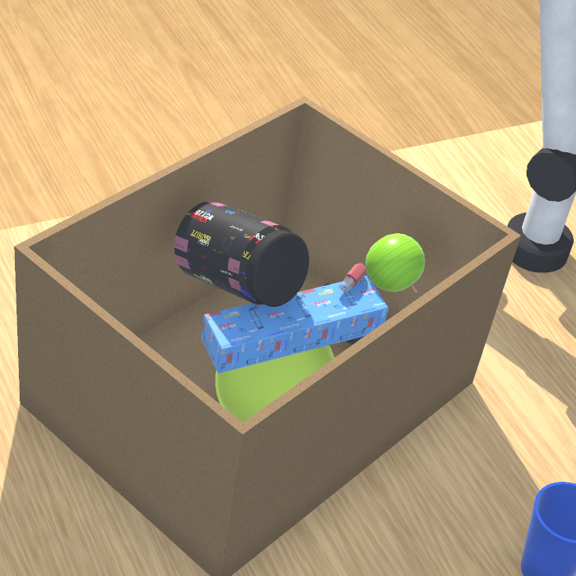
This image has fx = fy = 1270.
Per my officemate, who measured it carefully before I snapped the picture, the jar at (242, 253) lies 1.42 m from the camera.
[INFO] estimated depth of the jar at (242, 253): 1.42 m.
